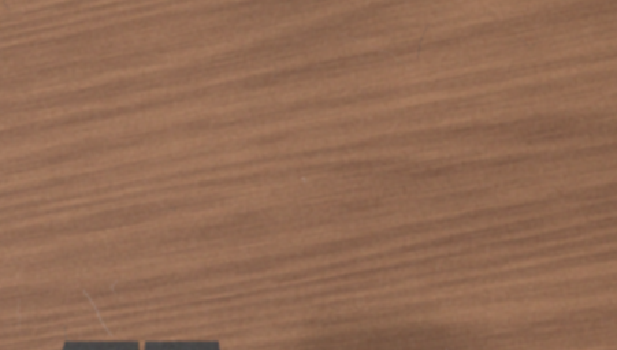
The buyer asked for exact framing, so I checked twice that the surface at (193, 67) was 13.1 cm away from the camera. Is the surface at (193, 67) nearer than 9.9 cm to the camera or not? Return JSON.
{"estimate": false}
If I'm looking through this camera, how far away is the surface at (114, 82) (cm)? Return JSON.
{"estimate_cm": 13.2}
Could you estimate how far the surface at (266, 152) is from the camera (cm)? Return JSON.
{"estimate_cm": 12.9}
